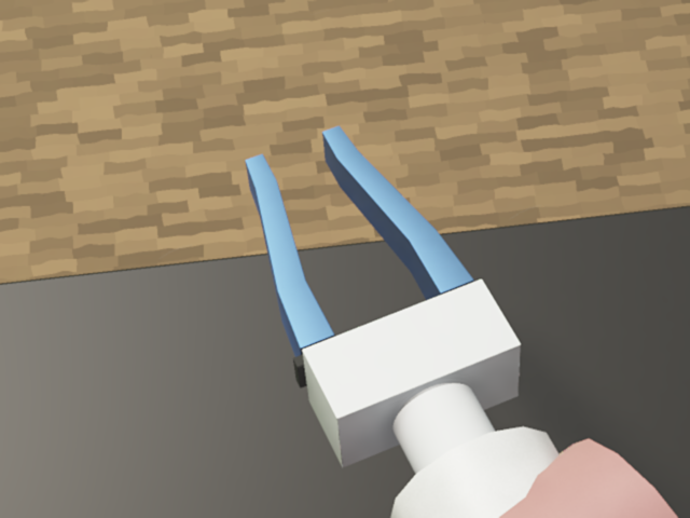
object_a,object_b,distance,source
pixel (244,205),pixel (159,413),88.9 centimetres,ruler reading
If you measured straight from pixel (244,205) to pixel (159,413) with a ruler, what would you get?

88.9 centimetres

